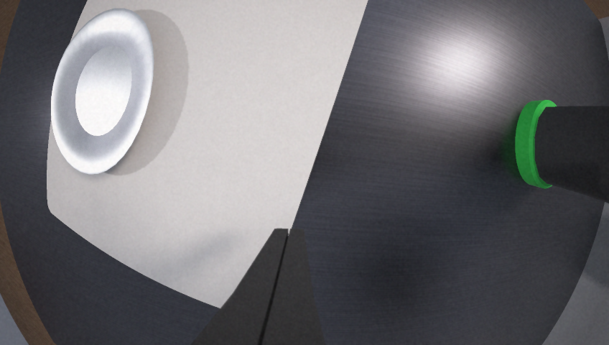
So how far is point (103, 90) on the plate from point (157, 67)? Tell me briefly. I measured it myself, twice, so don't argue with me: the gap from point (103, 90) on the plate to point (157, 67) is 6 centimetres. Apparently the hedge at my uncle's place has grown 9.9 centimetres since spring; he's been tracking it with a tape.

The Euclidean distance from point (103, 90) on the plate to point (157, 67) measures 6 centimetres.

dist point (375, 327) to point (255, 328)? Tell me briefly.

Between point (375, 327) and point (255, 328), the distance is 19.9 centimetres.

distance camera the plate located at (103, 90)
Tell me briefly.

The z-distance from the camera to the plate located at (103, 90) is 14.3 centimetres.

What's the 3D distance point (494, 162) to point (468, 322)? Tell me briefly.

A string stretched from point (494, 162) to point (468, 322) would measure 19.2 centimetres.

